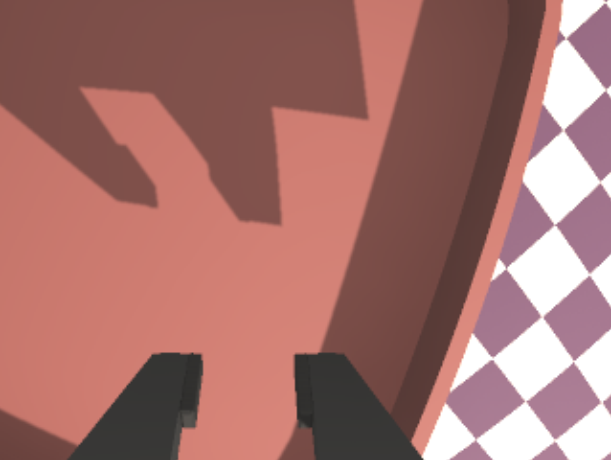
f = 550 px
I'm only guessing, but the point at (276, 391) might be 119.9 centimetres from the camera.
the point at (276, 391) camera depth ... 13 centimetres
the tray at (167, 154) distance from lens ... 12.5 centimetres
